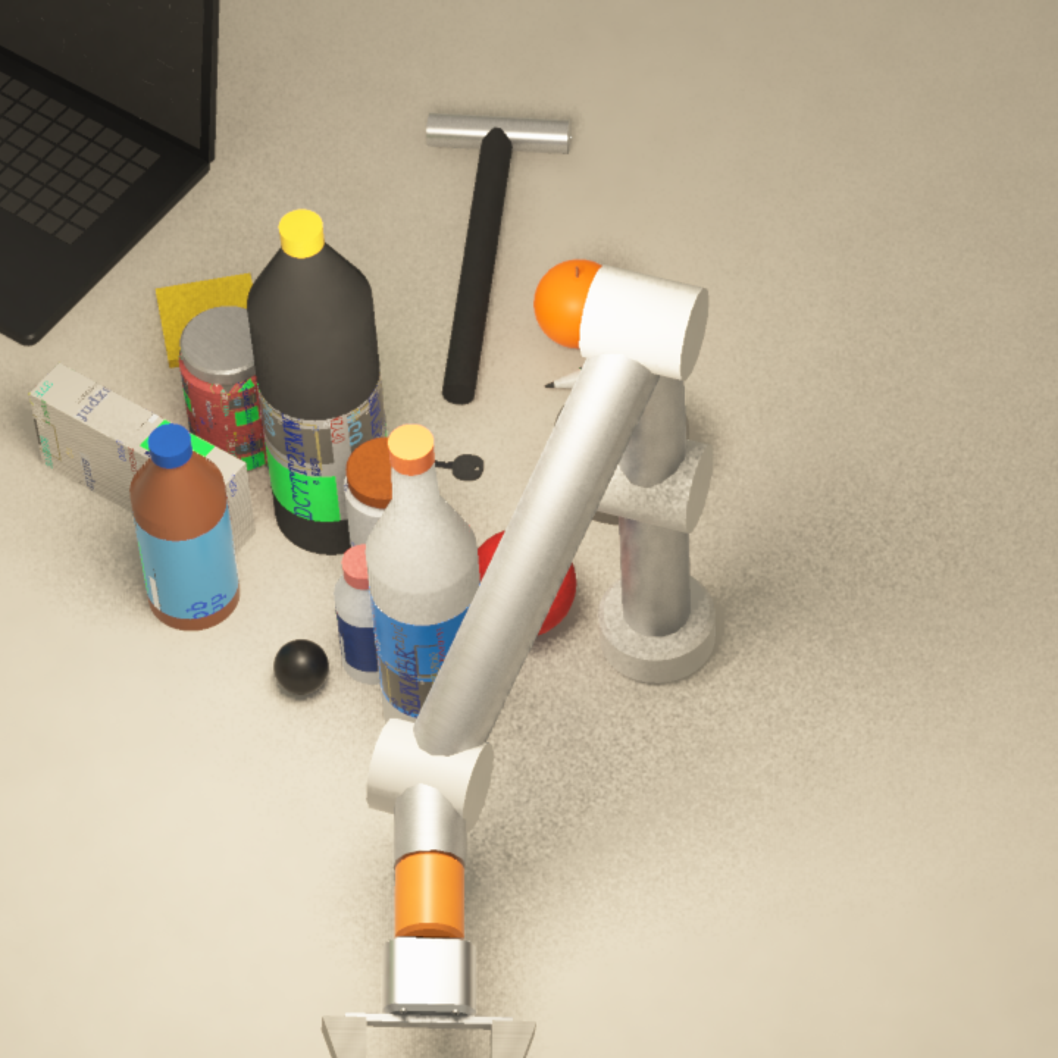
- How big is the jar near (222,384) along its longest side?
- 0.11m
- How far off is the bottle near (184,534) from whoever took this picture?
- 3.24m
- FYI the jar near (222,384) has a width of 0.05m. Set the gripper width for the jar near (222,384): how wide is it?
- 0.05m
